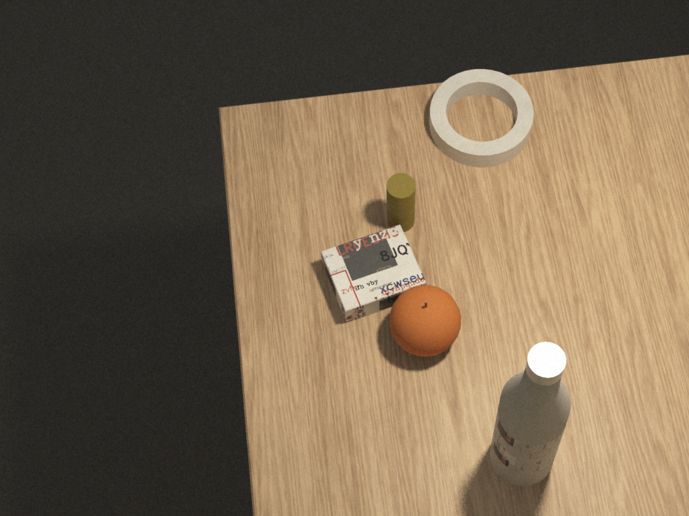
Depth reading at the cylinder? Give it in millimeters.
1261 millimeters
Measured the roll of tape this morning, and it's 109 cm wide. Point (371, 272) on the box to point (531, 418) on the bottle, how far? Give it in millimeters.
276 millimeters
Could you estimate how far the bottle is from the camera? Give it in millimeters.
1056 millimeters
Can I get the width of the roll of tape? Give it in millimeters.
That 109 cm doesn't fit this picture. I'd estimate 109 millimeters.
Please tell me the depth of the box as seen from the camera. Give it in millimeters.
1266 millimeters
